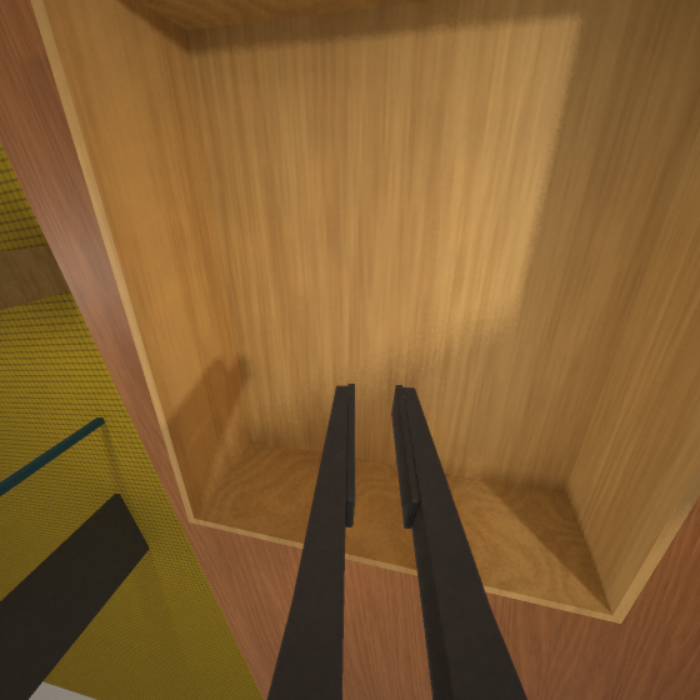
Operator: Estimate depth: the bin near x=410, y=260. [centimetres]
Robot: 21.6
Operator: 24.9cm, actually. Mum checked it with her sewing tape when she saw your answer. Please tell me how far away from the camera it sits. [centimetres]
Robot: 24.9
